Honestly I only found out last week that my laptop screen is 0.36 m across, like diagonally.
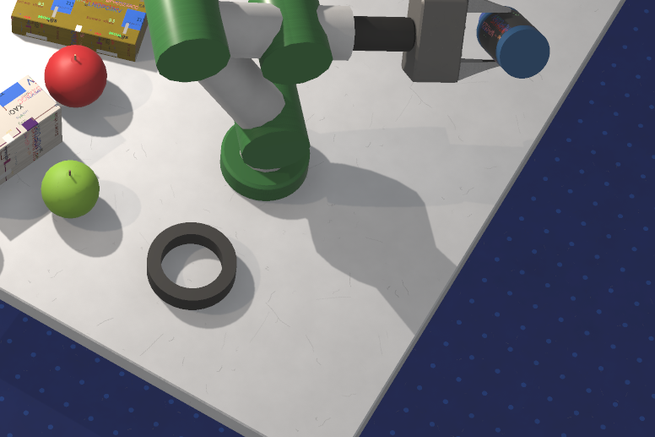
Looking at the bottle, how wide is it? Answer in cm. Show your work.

Distance from the camera ≈ 255.7 cm
Opposite edges: (494, 59), (529, 23)
Size in the image = √((529 − 494)² + (59 − 23)²) = 50 px
Focal length ≈ 2190 px
True size = distance from the camera × size in the image / focal length = 255.7 × 50 / 2190 = 5.8 cm
